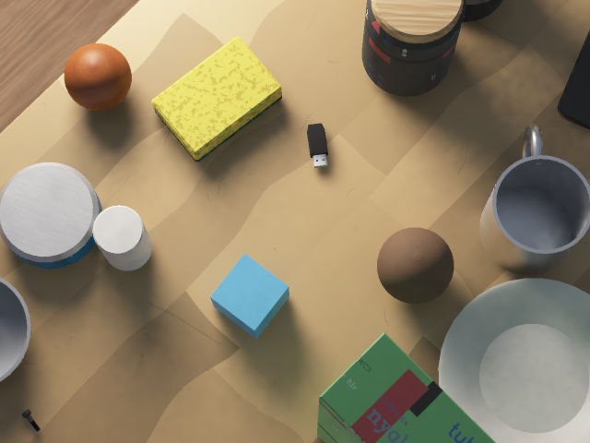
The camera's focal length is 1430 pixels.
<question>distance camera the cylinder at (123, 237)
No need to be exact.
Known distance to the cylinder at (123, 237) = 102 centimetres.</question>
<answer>102 centimetres</answer>
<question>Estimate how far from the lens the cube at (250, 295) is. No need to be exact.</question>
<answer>approximately 103 centimetres</answer>
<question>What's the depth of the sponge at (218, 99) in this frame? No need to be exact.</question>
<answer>approximately 108 centimetres</answer>
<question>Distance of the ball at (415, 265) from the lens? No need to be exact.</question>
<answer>approximately 102 centimetres</answer>
